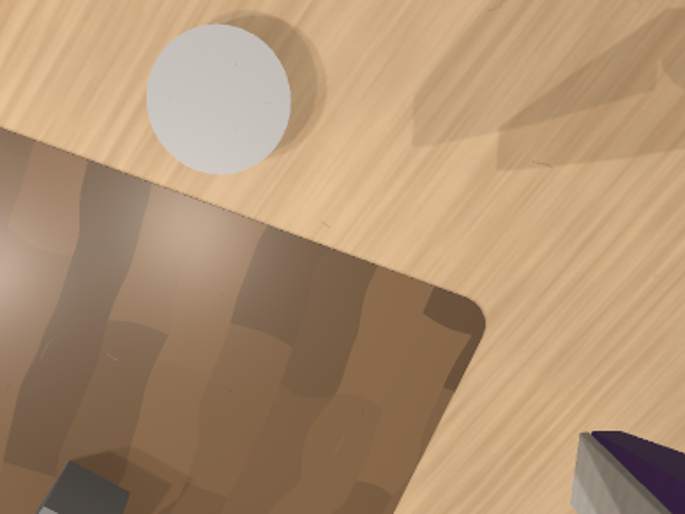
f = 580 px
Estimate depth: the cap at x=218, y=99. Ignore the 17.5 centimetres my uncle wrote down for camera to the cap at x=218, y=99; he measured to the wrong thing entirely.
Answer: Around 18.5 centimetres
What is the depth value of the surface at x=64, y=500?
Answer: Around 20.6 centimetres
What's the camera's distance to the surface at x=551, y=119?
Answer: Around 21.4 centimetres
